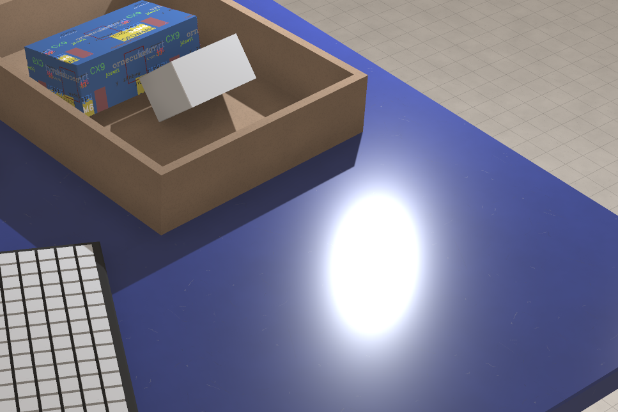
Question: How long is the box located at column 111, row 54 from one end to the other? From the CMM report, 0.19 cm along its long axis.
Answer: It looks closer to 0.19 metres, so I'd double-check that 0.19 cm.

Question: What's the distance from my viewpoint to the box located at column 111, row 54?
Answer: That's 1.74 metres.

